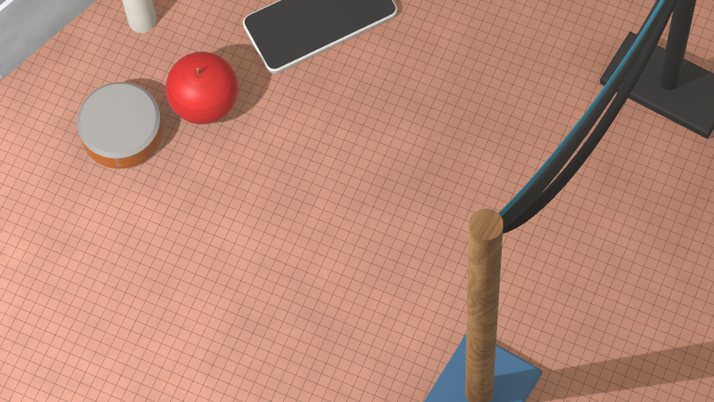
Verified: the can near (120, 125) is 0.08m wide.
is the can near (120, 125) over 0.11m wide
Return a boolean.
false
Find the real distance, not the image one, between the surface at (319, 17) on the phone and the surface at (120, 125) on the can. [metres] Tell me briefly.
0.23m
